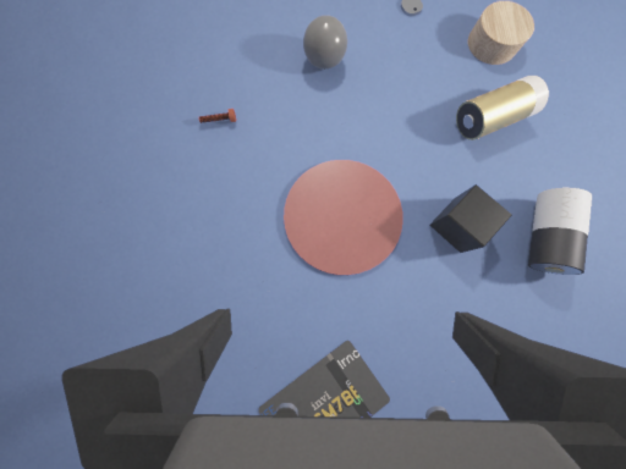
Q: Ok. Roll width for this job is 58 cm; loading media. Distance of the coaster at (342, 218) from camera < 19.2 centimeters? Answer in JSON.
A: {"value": false}
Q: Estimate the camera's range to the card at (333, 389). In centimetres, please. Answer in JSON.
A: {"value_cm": 21.1}
